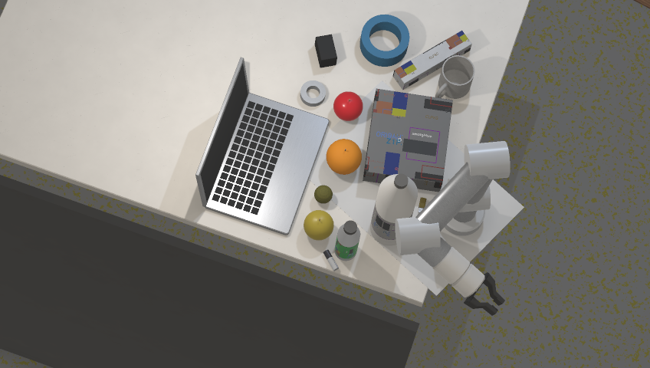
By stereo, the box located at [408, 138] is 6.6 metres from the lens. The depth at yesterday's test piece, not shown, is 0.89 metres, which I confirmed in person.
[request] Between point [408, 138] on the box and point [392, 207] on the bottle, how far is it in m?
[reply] 0.38 metres.
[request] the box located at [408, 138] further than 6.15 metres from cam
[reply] Yep.
